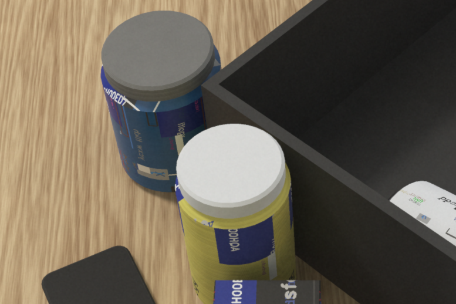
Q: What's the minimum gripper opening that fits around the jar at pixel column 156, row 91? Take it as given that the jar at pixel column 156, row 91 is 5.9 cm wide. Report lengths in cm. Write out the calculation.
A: True size = 5.9 cm (your figure)
No estimate is needed, so the answer is 5.9 cm.
